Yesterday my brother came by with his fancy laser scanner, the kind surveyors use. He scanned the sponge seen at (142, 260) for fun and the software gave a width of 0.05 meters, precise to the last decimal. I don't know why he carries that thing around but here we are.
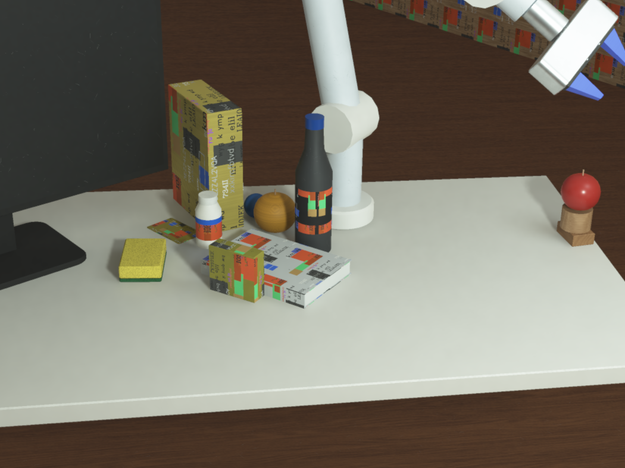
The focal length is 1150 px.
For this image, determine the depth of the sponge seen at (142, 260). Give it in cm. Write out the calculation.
Real span: about 5.0 cm (as stated)
Edges: (120, 260), (165, 260)
Span in the image = 165 - 120 = 45 px
Distance = focal length * real span / span in the image = 1150 * 5.0 / 45 = 127.8 cm
